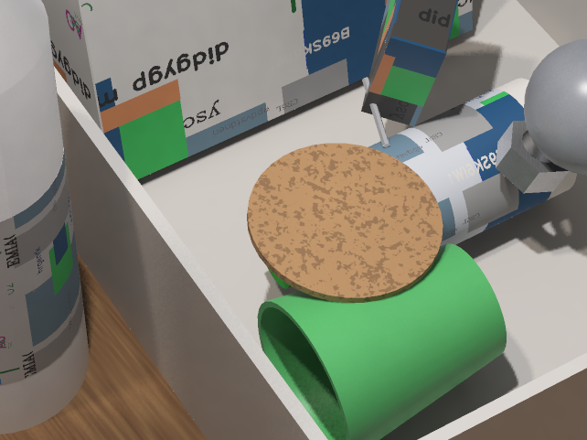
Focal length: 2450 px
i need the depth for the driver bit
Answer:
48.1 inches
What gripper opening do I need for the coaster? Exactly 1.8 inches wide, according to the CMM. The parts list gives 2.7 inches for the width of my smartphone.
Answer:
1.8 inches
